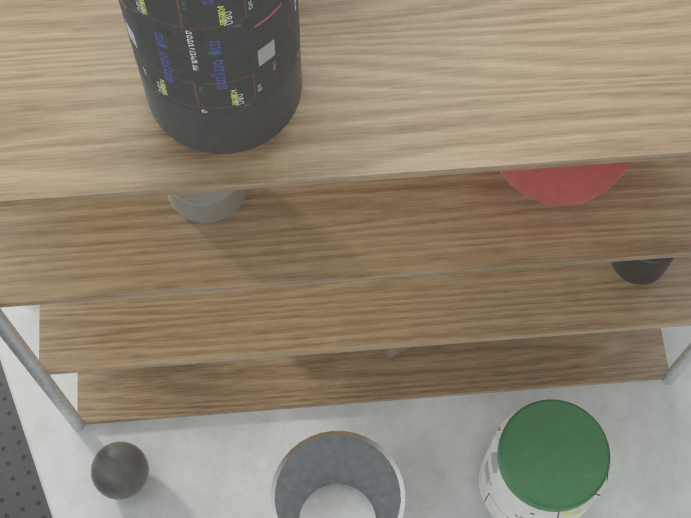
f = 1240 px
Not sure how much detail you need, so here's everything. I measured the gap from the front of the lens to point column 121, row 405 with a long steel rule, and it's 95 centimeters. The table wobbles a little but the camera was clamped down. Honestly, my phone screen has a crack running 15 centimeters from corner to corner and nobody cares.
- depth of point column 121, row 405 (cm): 95
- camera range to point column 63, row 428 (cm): 94.9
